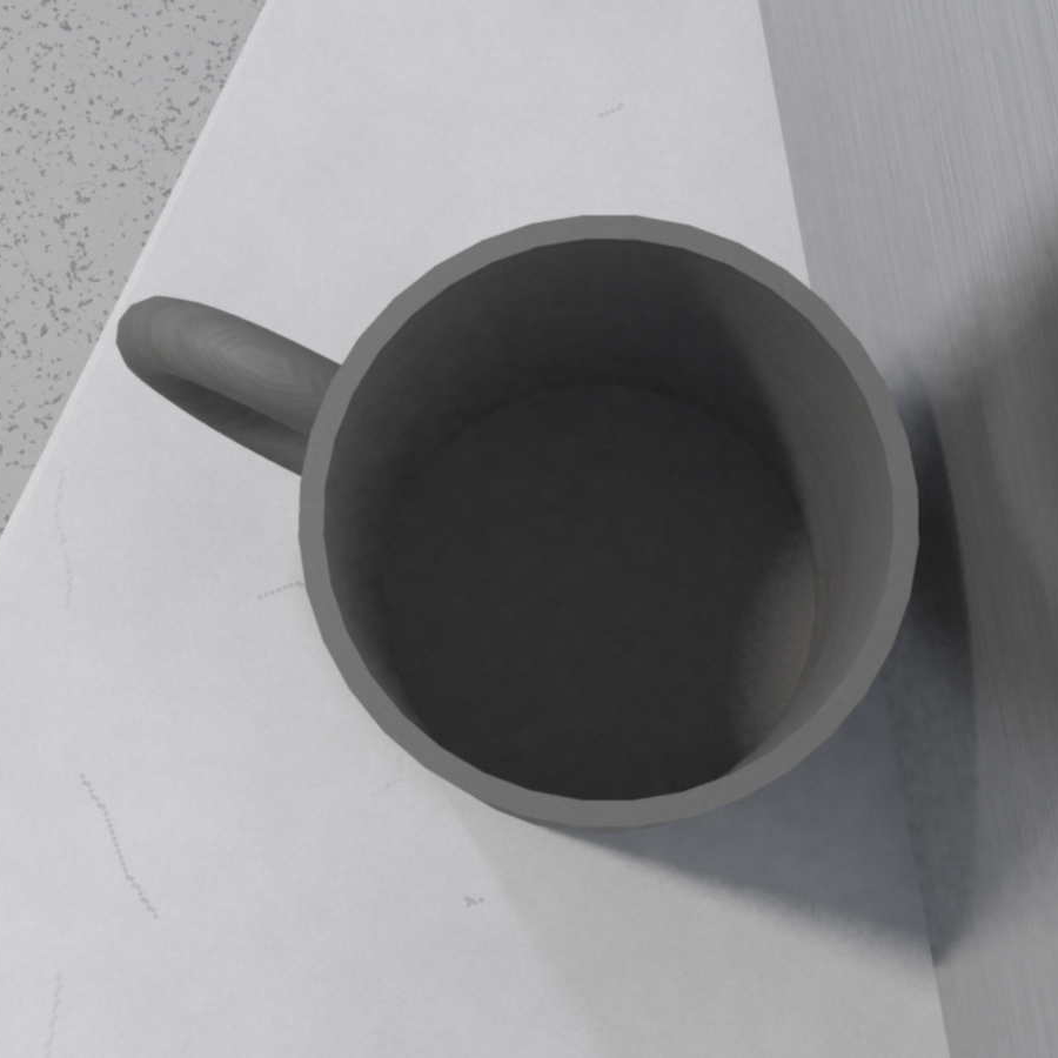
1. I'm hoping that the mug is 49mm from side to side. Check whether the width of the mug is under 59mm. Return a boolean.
False
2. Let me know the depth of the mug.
328mm
